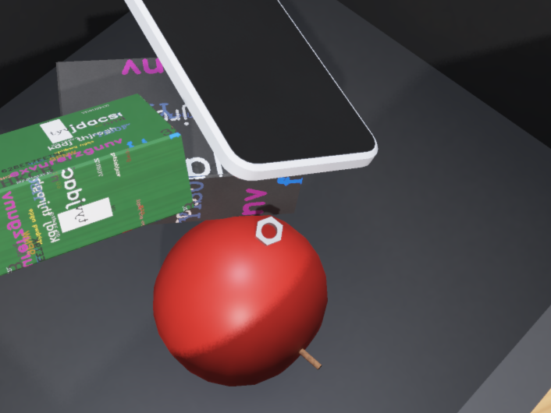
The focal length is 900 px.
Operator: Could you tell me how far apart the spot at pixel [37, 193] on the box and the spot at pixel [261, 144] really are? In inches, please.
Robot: Around 3.4 inches
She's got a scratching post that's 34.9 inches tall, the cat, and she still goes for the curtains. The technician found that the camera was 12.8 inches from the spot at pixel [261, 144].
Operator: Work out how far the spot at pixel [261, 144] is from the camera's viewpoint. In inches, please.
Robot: 12.8 inches
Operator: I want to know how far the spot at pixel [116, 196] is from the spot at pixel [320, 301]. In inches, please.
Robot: Around 4.2 inches
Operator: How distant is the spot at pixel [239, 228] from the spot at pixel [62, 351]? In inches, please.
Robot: Around 4.3 inches
